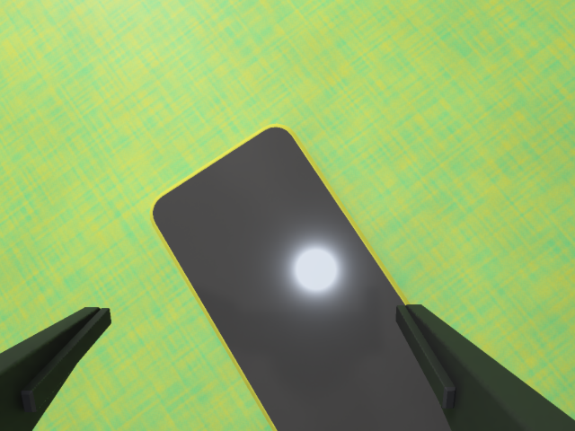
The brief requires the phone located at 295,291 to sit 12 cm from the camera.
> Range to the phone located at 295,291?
The camera is separated from the phone located at 295,291 by 15.1 cm.
